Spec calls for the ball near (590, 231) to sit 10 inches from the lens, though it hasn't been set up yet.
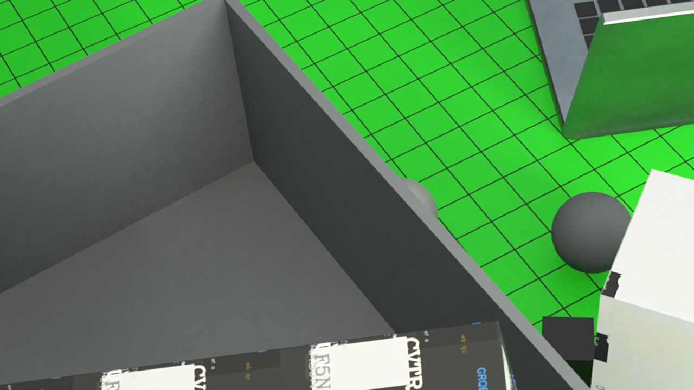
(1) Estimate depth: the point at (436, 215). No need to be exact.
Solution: 41 inches
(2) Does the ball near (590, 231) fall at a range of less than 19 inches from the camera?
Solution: nope
